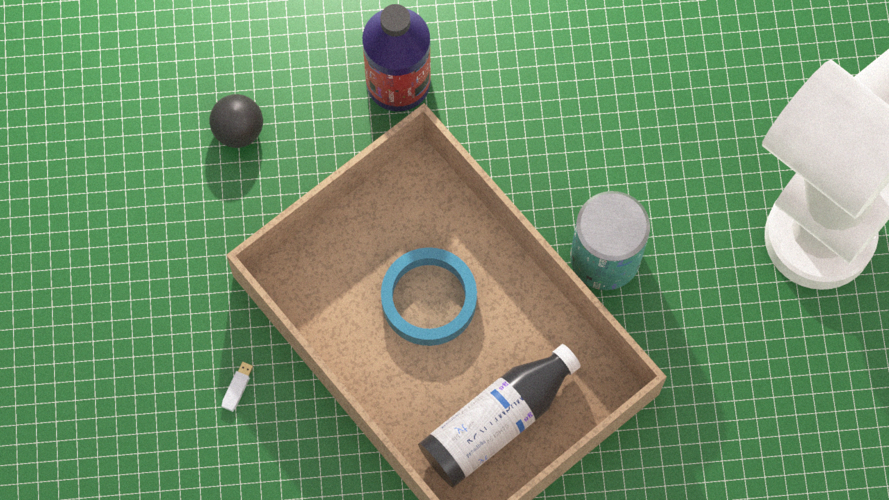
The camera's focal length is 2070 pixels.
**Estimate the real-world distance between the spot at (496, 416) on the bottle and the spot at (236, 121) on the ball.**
Around 1.4 feet, point to point.

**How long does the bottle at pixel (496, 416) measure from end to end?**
My estimate is 0.6 feet.

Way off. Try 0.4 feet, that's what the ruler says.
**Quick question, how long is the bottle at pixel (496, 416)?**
0.4 feet end to end.

